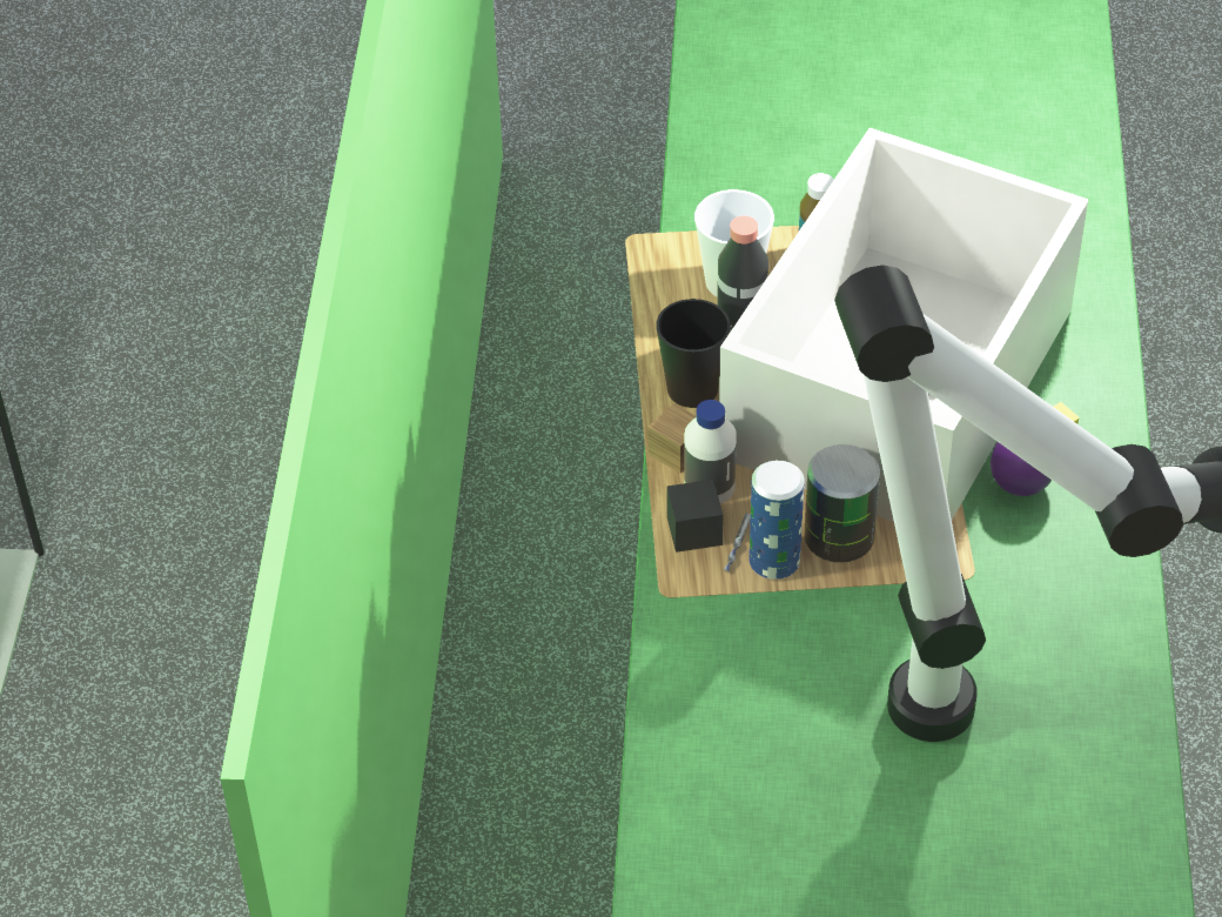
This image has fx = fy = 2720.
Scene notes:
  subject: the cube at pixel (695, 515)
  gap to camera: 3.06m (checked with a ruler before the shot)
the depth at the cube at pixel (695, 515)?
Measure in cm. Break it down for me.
Depth ≈ 306.0 cm (given)
No estimate is needed, so the answer is 306.0 cm.
